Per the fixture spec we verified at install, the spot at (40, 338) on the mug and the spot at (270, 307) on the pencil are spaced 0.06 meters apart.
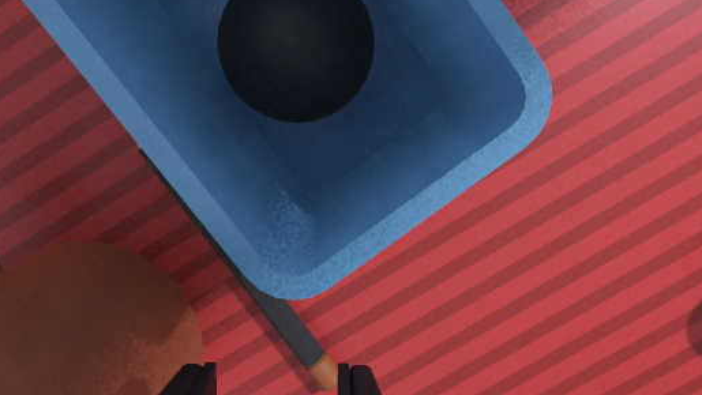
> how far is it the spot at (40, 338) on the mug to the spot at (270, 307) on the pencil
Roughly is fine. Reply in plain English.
It comes to 0.06 meters.
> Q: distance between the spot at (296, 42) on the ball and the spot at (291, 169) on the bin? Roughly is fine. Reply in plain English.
Straight line: 0.04 meters.
